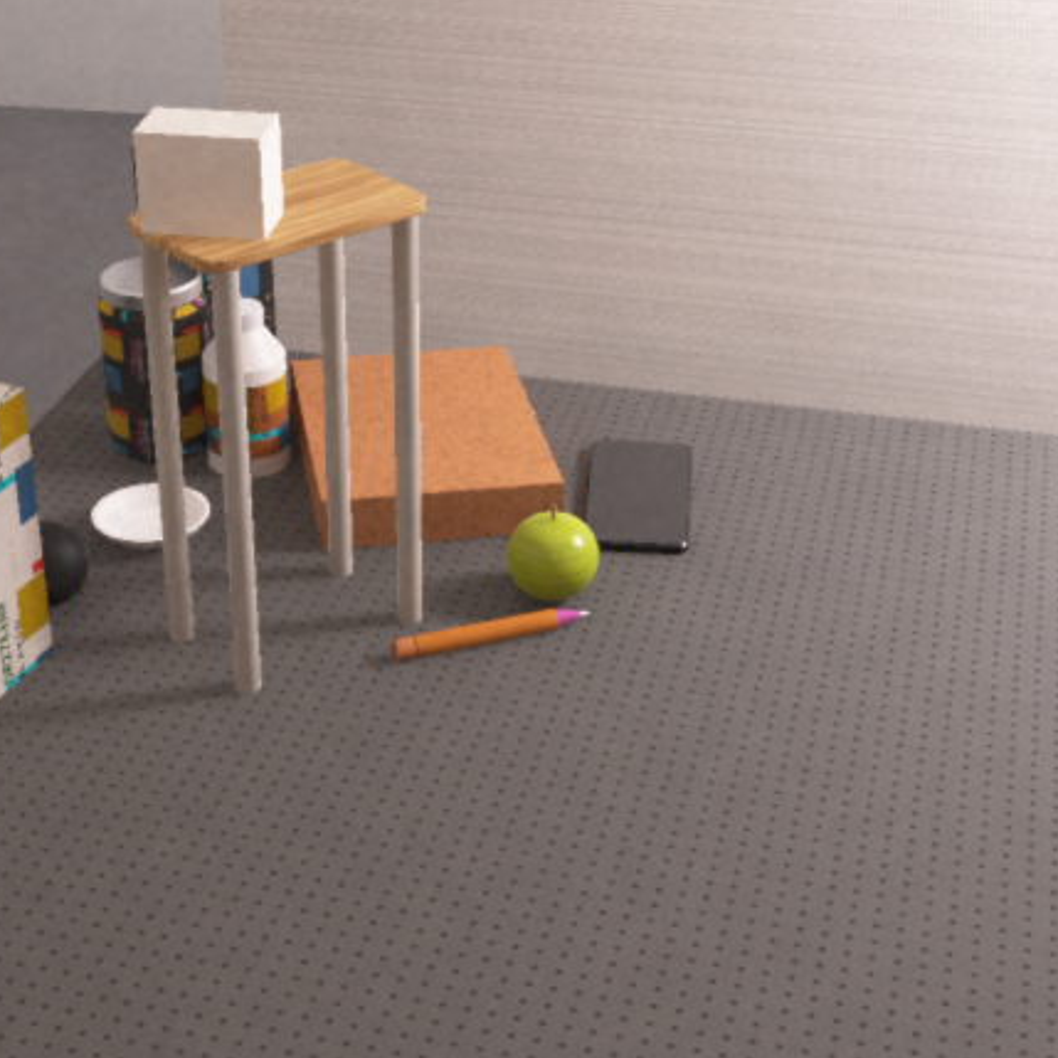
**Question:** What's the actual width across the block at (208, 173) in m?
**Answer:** 0.079 metres.

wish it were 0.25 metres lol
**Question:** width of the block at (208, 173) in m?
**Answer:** 0.079 metres.

